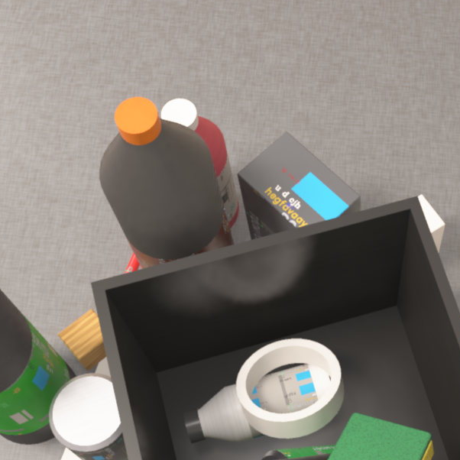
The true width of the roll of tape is 9 centimeters.
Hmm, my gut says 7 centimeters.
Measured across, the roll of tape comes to 9 centimeters.
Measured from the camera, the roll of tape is 81 centimeters away.
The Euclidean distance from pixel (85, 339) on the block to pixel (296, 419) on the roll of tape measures 23 centimeters.
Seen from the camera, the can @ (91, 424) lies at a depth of 79 centimeters.
